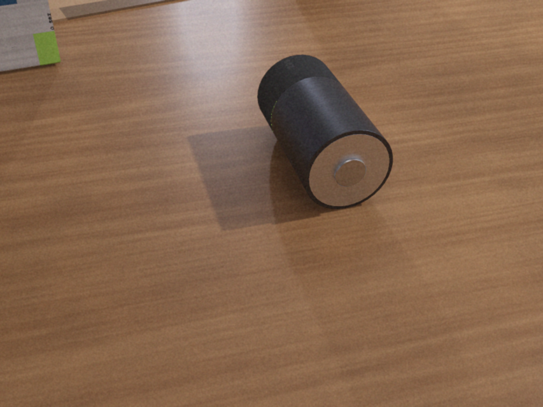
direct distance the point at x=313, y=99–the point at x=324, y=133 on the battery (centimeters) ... 2.1
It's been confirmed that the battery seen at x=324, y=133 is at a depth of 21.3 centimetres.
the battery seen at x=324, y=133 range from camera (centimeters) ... 21.3
